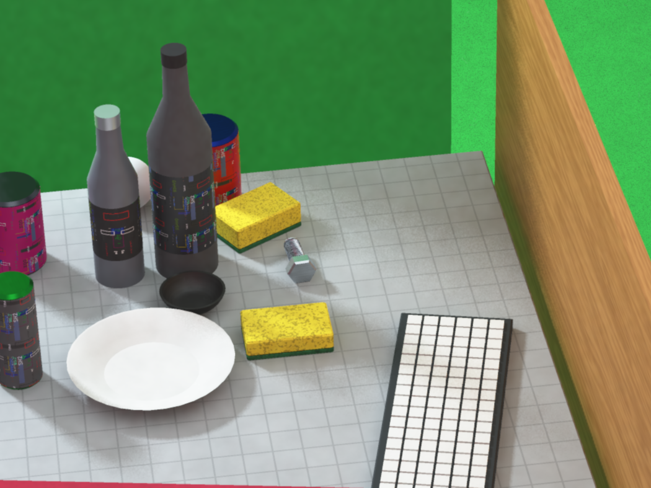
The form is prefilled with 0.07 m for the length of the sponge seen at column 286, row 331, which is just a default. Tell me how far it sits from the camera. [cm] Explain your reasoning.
Actual size ~ 10.3 cm
Edge pixels: (242, 335), (331, 326)
Apparent size = sqrt((331 - 242)**2 + (335 - 326)**2) = 89 px
Focal length ~ 2750 px
Depth = focal length * actual size / apparent size = 2750 * 10.3 / 89 = 318.3 cm
